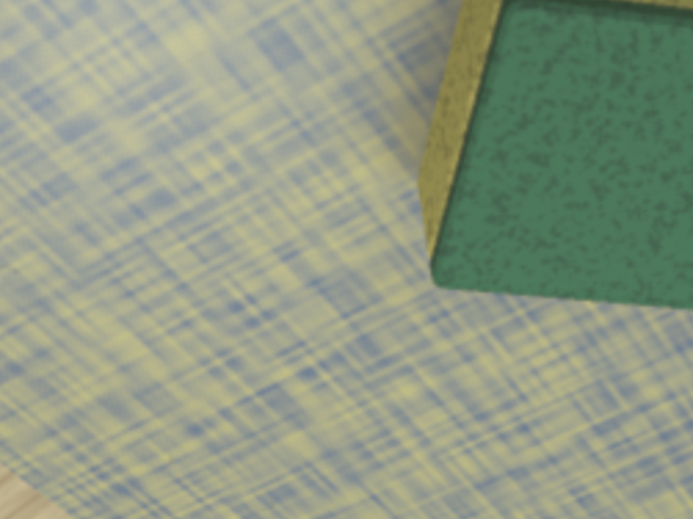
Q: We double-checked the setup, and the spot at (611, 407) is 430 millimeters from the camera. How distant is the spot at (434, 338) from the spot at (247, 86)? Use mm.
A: 106 millimeters
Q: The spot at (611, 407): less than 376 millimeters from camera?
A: No
